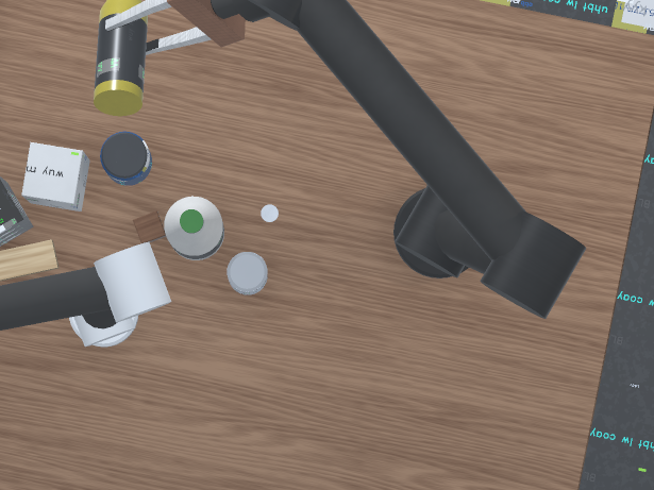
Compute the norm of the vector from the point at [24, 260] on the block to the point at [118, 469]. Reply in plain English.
Roughly 31 centimetres.

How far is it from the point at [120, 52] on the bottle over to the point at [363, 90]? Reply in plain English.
Straight line: 34 centimetres.

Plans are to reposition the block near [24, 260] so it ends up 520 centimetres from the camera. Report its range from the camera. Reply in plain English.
It's 495 centimetres away.

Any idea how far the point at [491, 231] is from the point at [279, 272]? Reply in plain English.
I'd say 48 centimetres.

